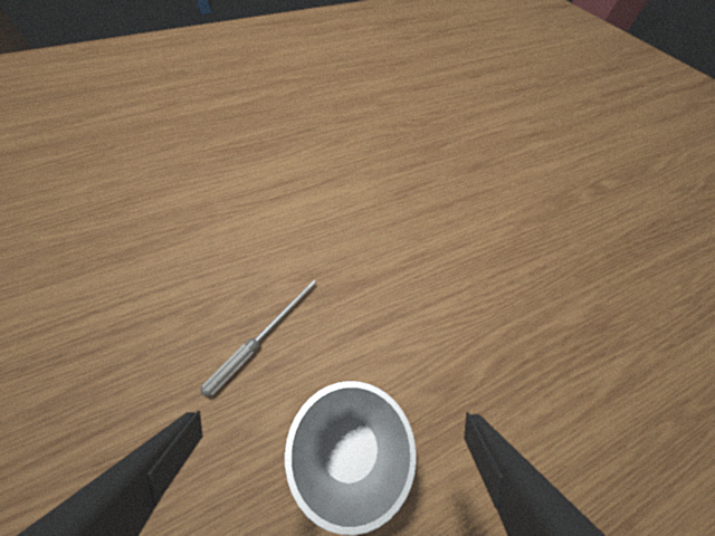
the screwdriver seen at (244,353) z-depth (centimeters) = 28.2
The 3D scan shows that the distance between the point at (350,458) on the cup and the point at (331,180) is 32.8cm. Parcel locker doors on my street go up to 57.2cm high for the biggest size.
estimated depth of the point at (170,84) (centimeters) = 52.5
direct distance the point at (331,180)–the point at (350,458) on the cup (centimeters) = 32.8
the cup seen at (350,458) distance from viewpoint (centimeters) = 25
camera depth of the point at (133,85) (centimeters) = 51.9
